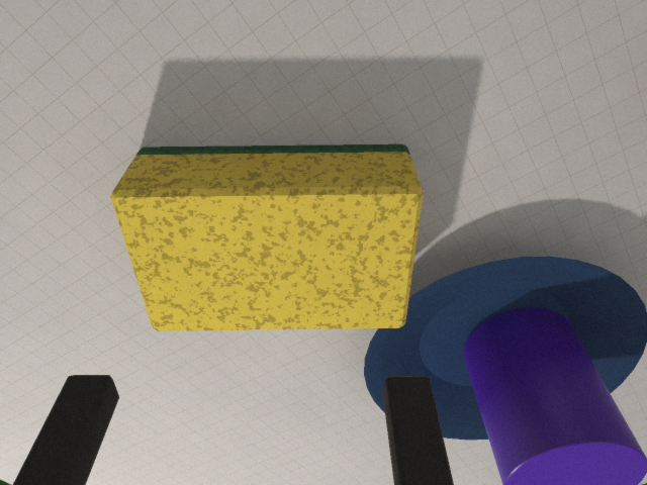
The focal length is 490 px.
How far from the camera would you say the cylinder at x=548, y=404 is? 20.6 centimetres
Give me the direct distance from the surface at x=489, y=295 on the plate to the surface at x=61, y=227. 20.8 centimetres
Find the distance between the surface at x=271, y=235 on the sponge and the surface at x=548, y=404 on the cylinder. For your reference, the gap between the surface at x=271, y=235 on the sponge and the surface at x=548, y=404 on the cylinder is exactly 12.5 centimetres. 12.5 centimetres
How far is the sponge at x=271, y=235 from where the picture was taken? 16.6 centimetres
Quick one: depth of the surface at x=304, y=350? 25.1 centimetres
